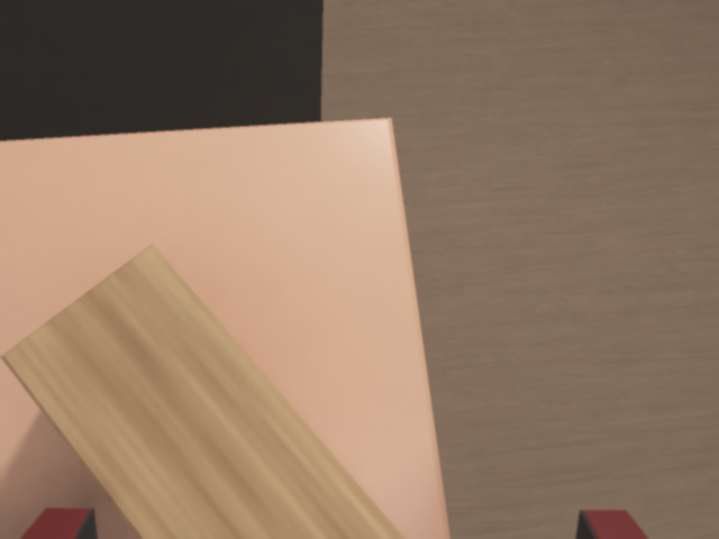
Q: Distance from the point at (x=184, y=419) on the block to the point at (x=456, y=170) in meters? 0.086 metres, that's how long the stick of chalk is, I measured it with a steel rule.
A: Roughly 1.131 metres in a straight line.
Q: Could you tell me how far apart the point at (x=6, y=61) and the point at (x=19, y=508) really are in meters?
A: Straight line: 0.658 metres.
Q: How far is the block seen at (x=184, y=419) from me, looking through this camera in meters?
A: Roughly 0.168 metres.
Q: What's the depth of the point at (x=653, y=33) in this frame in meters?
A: 1.385 metres.
